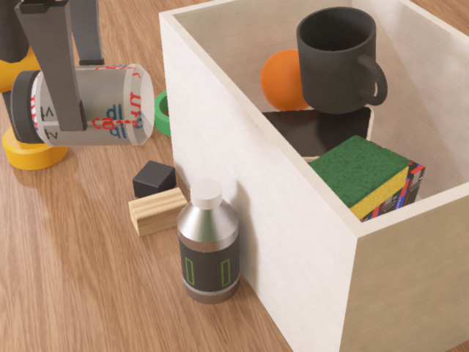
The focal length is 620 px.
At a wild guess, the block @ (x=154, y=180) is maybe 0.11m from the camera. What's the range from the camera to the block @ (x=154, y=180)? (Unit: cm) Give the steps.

Physical size ≈ 5.4 cm
Edges: (132, 183), (174, 170)
Size in the image = √((174 − 132)² + (183 − 170)²) = 44 px
Depth = focal length × physical size / size in the image = 620 × 5.4 / 44 = 76.1 cm
